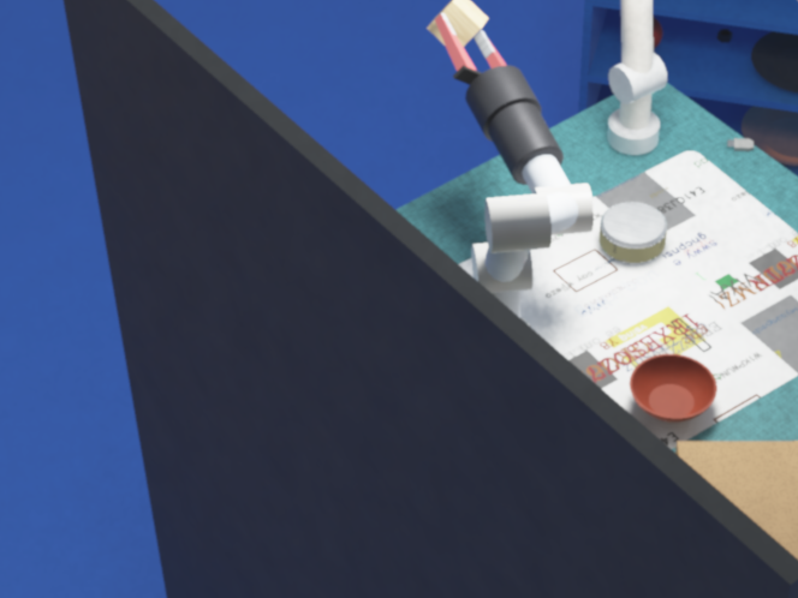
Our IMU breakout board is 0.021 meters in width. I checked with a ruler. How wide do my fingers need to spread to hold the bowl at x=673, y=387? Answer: 0.1 meters
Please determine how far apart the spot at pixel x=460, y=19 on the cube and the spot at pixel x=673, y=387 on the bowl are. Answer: 0.54 meters
